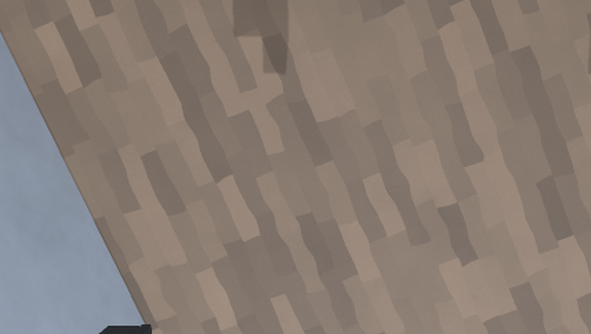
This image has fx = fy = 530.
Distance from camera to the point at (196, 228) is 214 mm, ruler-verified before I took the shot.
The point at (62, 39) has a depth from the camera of 210 mm.
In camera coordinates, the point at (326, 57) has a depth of 197 mm.
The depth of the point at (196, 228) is 214 mm.
